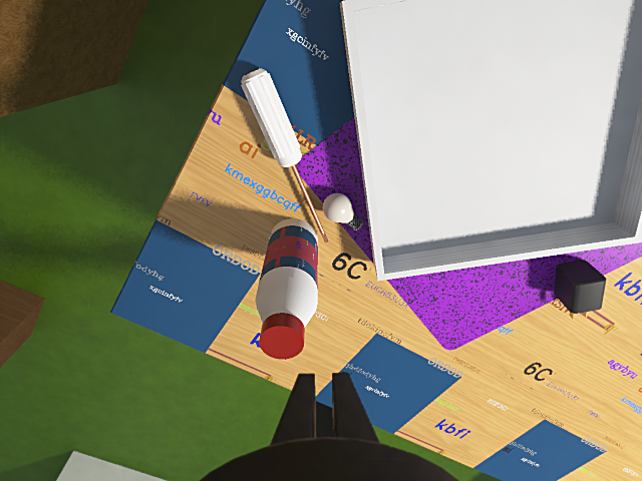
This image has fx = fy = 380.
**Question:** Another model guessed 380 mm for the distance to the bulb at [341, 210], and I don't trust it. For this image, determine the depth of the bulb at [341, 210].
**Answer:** 330 mm.

